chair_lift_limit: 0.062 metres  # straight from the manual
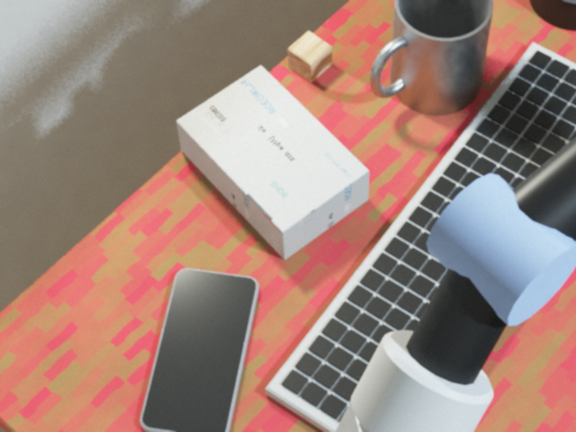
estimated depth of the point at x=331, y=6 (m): 2.036
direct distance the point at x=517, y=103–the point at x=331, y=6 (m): 0.866
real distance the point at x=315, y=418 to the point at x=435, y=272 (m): 0.166
